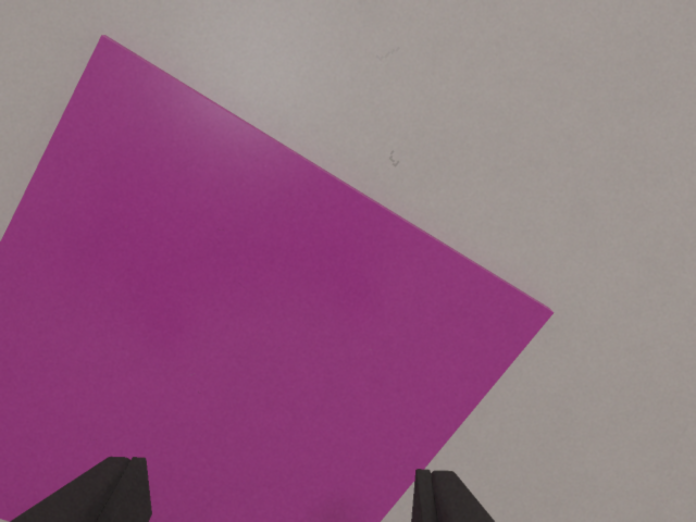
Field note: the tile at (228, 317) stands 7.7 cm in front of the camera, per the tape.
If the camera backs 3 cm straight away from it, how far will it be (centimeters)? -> 10.7 cm
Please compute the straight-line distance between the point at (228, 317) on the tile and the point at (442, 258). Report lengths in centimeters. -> 3 cm
